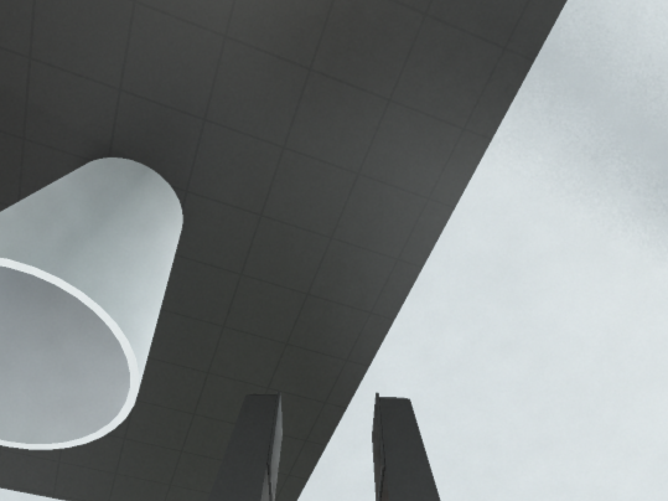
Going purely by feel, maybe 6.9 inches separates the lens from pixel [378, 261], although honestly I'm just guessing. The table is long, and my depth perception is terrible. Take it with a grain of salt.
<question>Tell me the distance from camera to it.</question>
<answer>11.4 inches.</answer>
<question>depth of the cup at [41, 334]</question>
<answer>9.1 inches.</answer>
